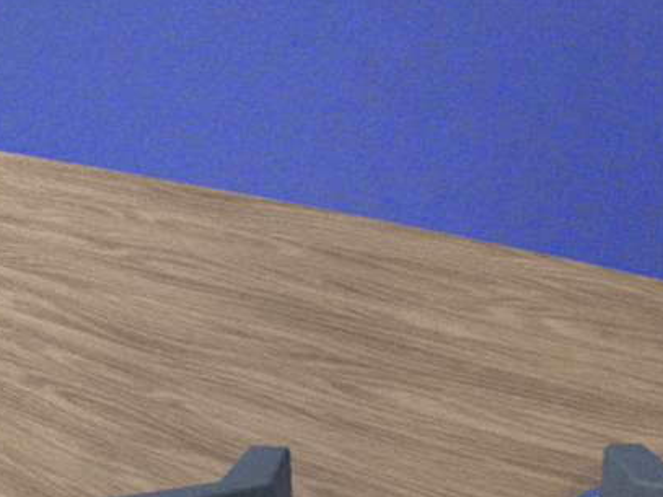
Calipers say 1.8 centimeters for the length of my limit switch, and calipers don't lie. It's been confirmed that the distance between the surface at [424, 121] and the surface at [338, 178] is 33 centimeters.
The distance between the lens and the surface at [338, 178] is 212.2 centimeters.
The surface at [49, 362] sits 57.3 centimeters from the camera.
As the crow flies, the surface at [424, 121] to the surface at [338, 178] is 33 centimeters.
